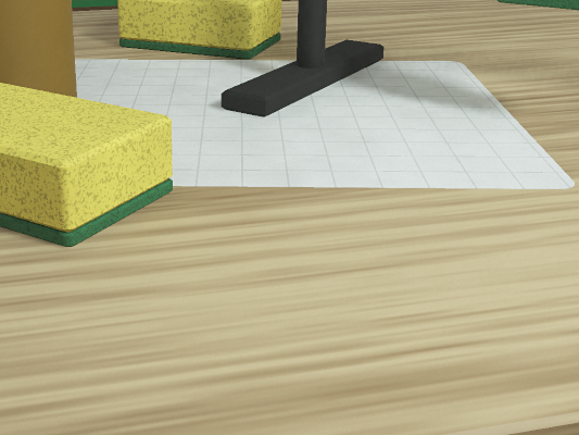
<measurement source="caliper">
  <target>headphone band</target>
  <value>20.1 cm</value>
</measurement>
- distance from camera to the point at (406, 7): 82.2 cm
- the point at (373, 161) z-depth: 44.7 cm
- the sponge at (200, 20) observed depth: 63 cm
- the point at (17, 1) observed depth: 46.7 cm
